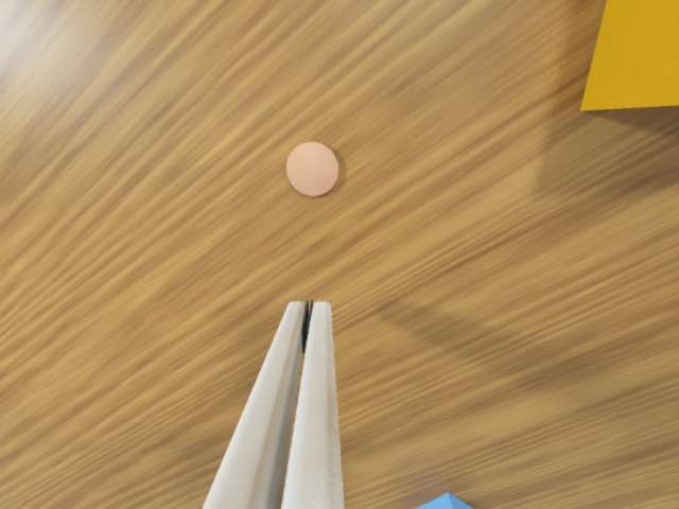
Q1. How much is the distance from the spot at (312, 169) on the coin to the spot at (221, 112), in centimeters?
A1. ~3.4 centimeters

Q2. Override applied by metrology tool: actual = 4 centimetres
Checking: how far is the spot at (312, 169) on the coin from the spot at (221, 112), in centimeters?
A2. 4 centimeters

